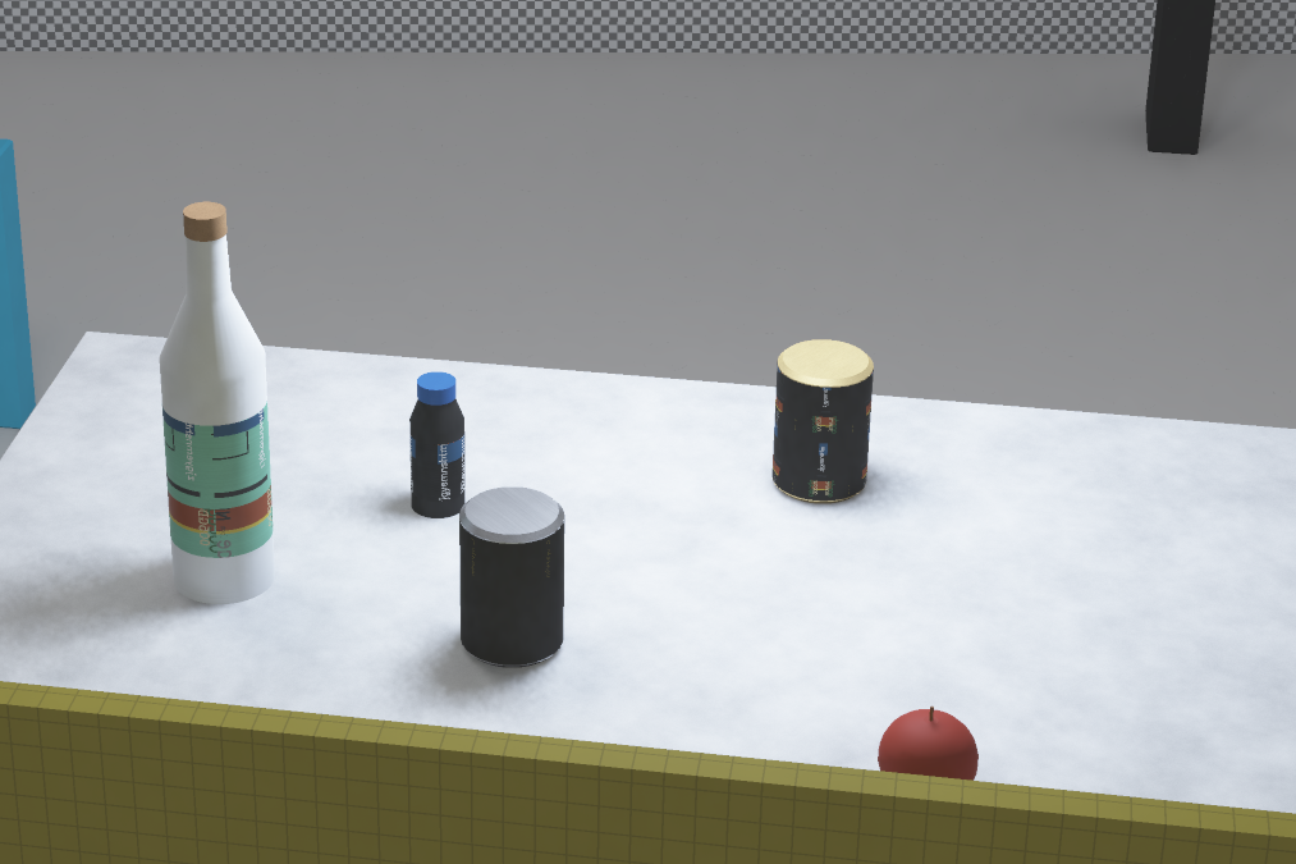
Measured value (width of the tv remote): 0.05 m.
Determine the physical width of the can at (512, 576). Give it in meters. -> The can at (512, 576) has a width of 0.07 m.
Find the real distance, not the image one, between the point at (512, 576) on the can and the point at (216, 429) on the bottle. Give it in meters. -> Measured in 3D, the distance from the point at (512, 576) on the can to the point at (216, 429) on the bottle is 0.24 m.
